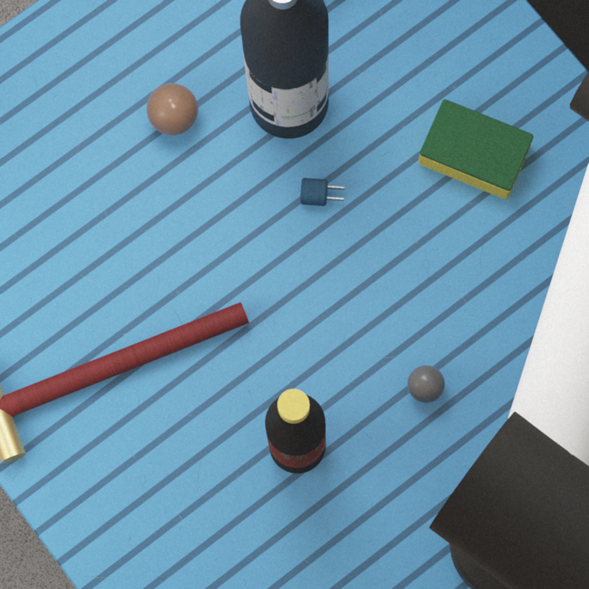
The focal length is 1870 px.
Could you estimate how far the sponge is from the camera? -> 2.02 m
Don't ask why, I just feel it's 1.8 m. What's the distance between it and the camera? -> 2.02 m
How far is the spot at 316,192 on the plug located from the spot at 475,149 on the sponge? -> 0.18 m
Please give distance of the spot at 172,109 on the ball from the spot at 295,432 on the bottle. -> 0.42 m
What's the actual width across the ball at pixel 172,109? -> 0.06 m
